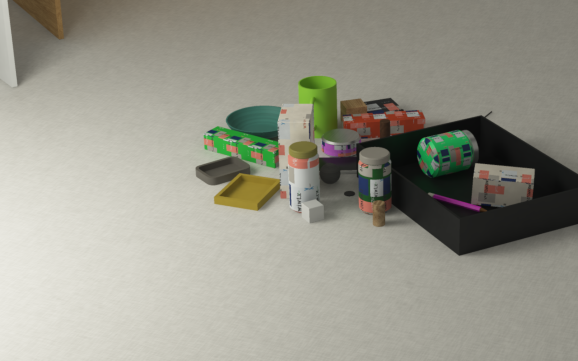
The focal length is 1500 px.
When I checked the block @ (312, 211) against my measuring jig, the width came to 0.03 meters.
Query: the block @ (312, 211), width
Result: The width across the block @ (312, 211) works out to 0.03 meters.
